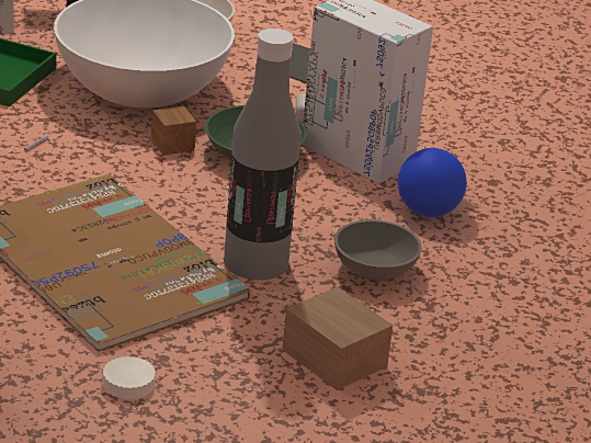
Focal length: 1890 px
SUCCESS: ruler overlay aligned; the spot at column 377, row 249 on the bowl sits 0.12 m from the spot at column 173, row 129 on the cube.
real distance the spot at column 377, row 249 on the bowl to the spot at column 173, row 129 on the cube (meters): 0.12
